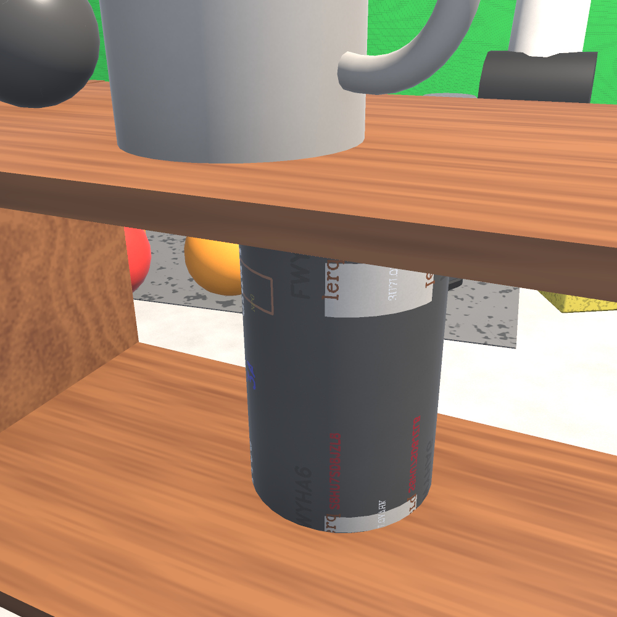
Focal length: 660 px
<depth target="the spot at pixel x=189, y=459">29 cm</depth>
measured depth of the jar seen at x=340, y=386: 22 cm.
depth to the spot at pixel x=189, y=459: 29 cm.
